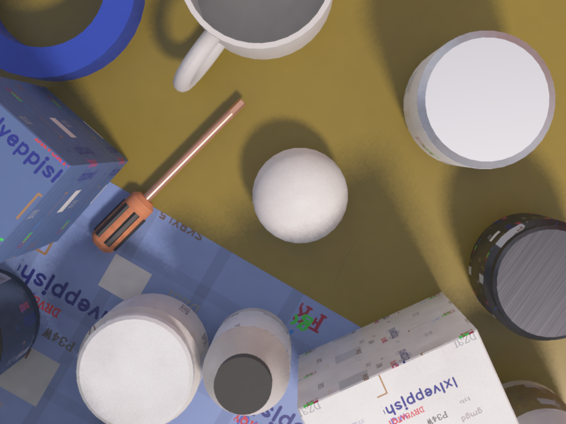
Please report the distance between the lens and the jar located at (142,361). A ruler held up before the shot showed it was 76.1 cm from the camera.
76.1 cm.
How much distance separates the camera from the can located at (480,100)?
73.6 cm from the camera.
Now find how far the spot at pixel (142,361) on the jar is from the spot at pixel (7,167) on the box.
I get 16.5 cm.
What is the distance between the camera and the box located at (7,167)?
The camera is 64.1 cm from the box located at (7,167).
